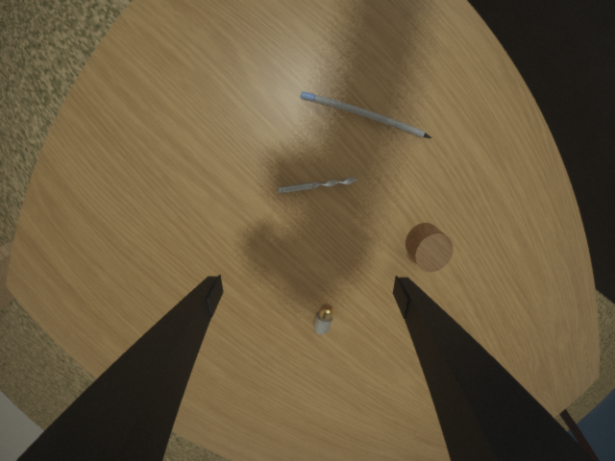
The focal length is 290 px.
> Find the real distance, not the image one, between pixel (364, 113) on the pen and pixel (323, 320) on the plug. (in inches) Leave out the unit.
9.1
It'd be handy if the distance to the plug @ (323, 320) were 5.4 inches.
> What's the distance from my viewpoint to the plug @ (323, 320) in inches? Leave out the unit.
12.9
